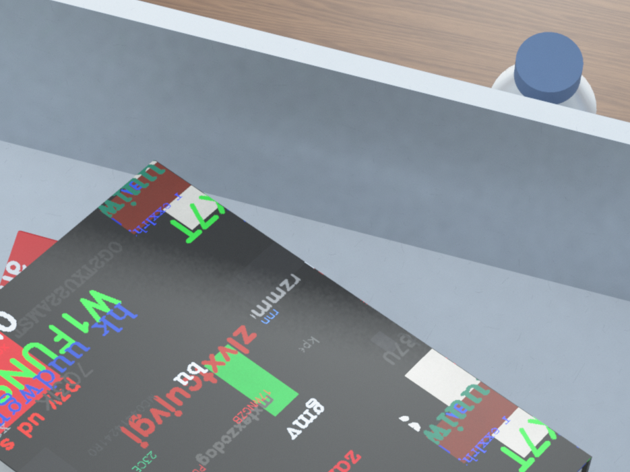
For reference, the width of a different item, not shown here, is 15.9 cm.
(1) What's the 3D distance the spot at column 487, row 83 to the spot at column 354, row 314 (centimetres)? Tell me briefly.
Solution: Roughly 118 cm in a straight line.
